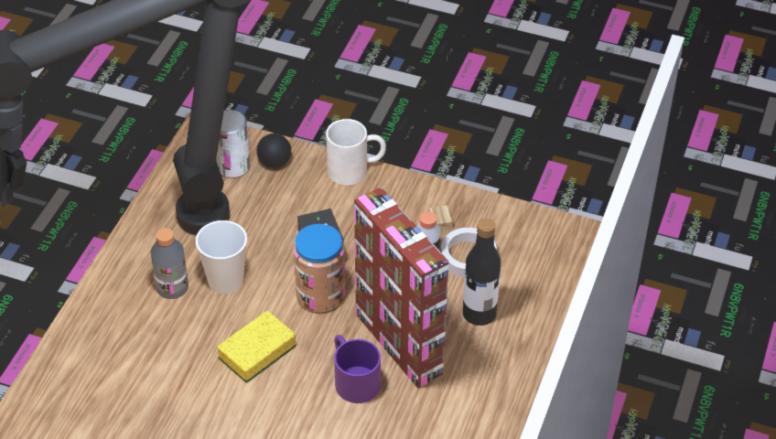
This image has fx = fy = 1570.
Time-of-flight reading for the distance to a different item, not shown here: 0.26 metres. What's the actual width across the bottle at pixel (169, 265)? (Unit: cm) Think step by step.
Depth ≈ 273.4 cm
Edges: (153, 266), (185, 261)
Size in the image = √((185 - 153)² + (266 - 261)²) = 32 px
True size = depth · size in the image / focal length = 273.4 · 32 / 1570 = 5.6 cm
